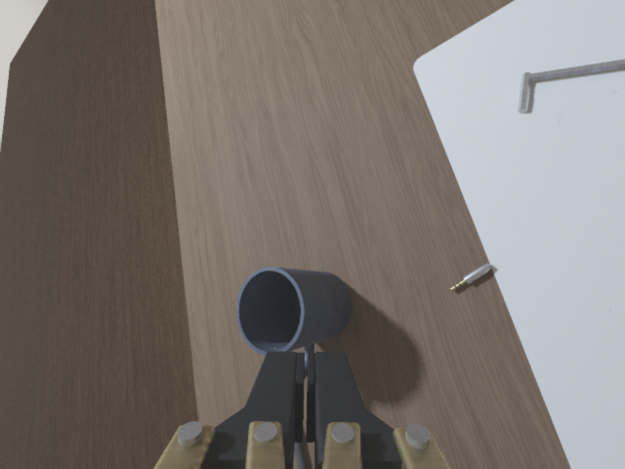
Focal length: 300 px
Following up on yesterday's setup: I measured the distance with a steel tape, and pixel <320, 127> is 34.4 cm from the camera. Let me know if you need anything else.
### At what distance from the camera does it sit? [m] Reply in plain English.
The distance from the camera to pixel <320, 127> is 0.344 meters.

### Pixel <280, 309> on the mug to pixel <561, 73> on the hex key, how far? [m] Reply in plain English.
Straight-line distance, pixel <280, 309> on the mug to pixel <561, 73> on the hex key: 0.306 meters.

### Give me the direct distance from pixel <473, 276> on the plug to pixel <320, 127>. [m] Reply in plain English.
Going straight from pixel <473, 276> on the plug to pixel <320, 127> covers 0.225 meters.

